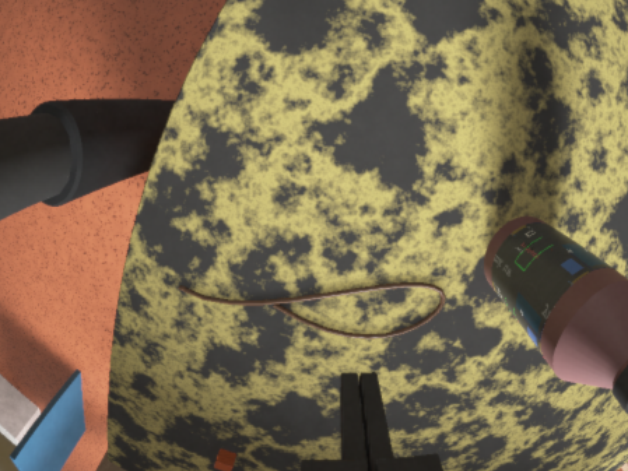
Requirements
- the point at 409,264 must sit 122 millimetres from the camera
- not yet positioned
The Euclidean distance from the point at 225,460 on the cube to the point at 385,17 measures 466 millimetres.
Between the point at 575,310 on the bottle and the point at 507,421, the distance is 269 millimetres.
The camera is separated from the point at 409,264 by 226 millimetres.
